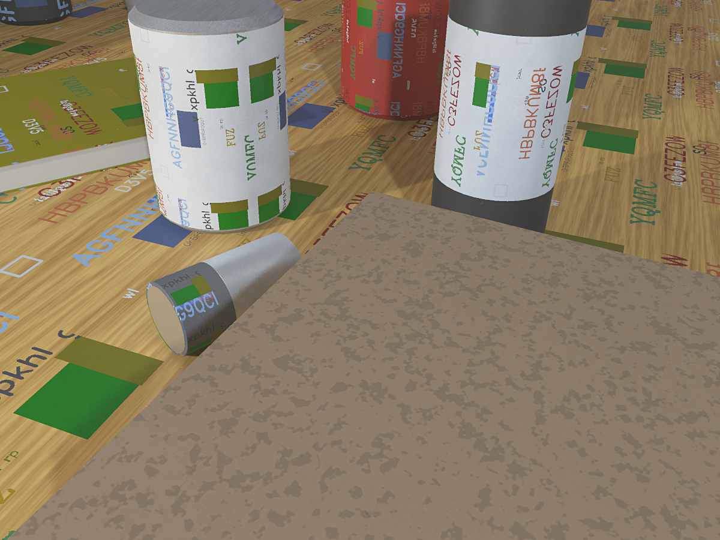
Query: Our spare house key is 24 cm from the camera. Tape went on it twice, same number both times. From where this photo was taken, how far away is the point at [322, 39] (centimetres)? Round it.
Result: Approximately 67 cm.
